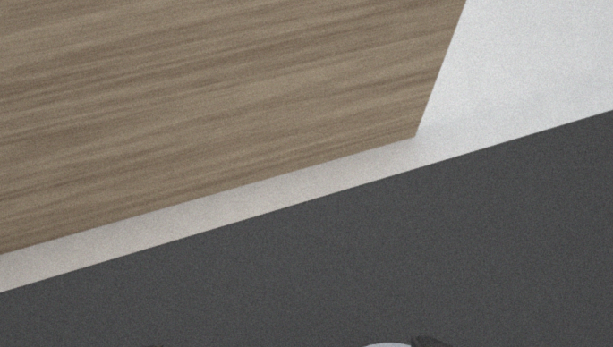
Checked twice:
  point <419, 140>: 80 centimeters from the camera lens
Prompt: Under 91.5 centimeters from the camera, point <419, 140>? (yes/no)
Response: yes

